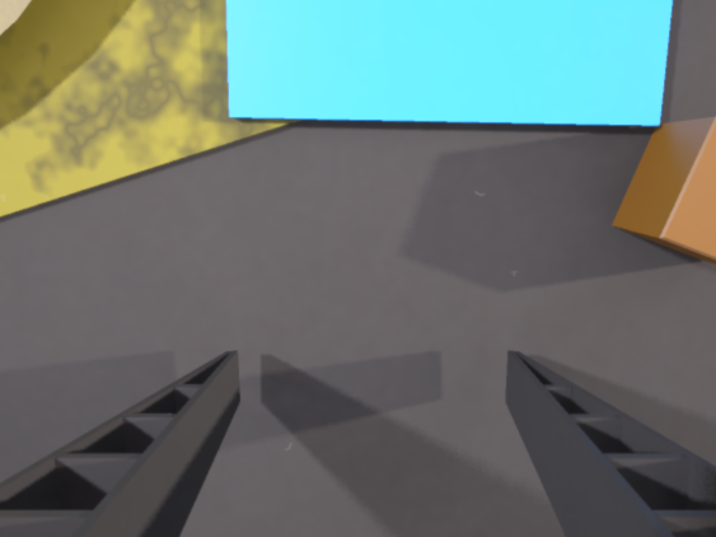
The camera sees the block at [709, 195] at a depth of 0.126 meters.
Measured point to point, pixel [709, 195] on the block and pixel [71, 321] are 0.161 meters apart.
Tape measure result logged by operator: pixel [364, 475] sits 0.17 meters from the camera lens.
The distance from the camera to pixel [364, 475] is 0.17 meters.
